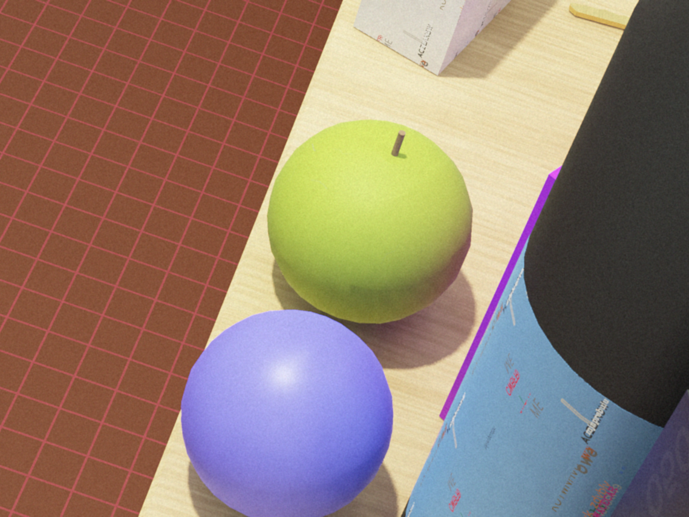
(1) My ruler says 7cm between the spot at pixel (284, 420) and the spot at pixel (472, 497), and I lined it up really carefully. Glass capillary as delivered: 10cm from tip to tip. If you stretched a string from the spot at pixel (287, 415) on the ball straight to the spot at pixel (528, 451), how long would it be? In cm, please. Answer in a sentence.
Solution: It comes to 9.6 cm.
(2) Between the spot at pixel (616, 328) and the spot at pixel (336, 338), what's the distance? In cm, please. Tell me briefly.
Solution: 14.5 cm
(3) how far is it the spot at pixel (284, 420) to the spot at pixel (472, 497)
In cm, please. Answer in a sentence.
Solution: No need to estimate: it's 7 cm.
